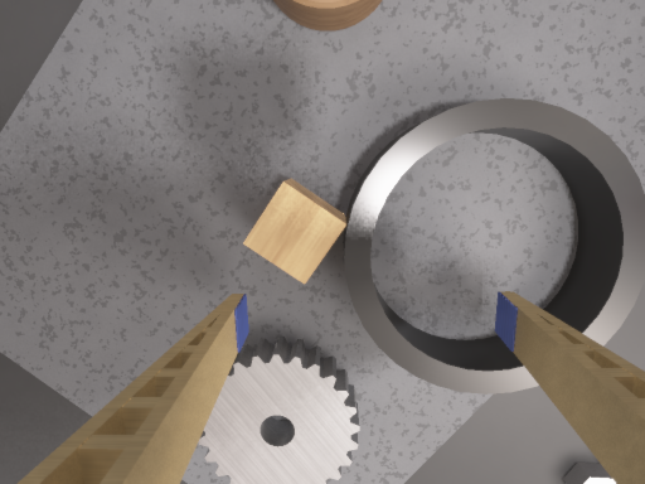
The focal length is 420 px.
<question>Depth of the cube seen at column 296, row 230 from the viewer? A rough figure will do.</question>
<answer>The distance between the lens and the cube seen at column 296, row 230 is 13 cm.</answer>
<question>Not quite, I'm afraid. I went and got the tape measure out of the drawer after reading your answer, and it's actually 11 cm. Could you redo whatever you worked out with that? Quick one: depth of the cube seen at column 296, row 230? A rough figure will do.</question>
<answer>Measured from the camera, the cube seen at column 296, row 230 is 11 cm away.</answer>
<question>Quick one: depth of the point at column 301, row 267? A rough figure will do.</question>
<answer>The point at column 301, row 267 sits 11 cm from the camera.</answer>
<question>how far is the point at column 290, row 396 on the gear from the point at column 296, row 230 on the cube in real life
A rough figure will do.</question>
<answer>The 3D distance between the point at column 296, row 230 on the cube and the point at column 290, row 396 on the gear comes to 5 cm.</answer>
